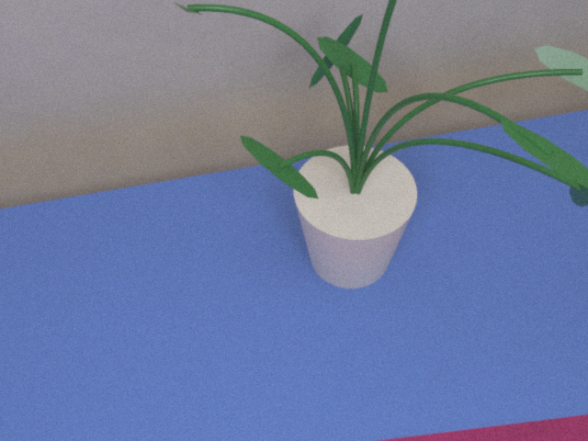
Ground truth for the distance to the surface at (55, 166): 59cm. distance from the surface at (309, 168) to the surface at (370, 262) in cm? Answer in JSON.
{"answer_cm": 6.1}

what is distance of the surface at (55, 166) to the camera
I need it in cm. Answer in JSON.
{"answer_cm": 59}

